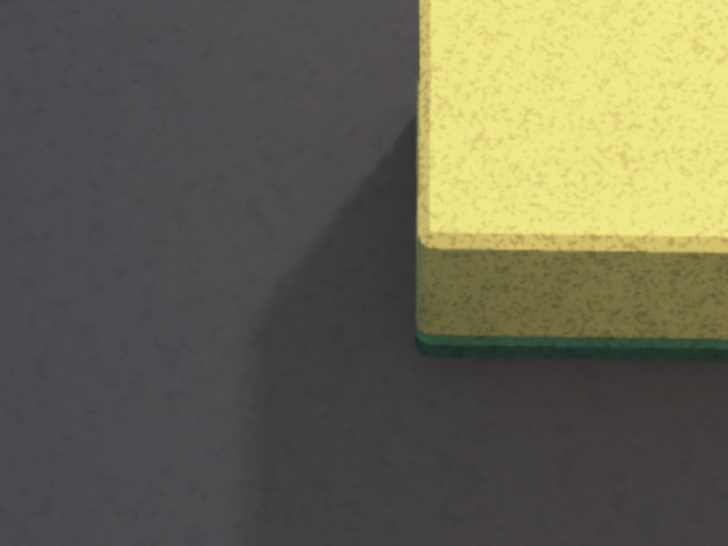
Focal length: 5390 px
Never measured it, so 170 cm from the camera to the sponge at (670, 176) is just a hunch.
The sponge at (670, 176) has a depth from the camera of 94 cm.
